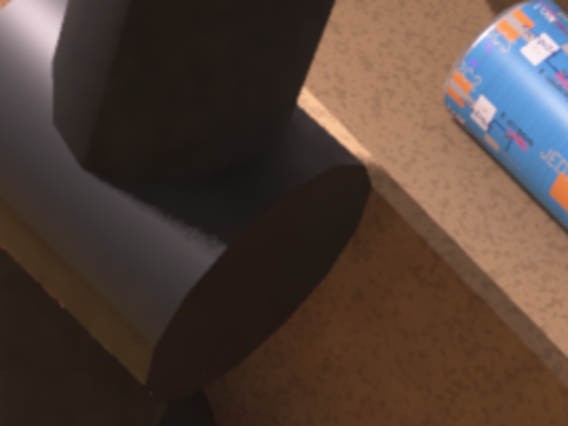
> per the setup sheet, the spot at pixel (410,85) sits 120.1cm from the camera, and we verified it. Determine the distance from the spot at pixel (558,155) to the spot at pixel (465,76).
6.2cm
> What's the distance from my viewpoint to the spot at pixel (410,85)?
120.1cm
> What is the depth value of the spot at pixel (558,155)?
112.3cm
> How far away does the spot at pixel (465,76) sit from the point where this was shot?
114.9cm
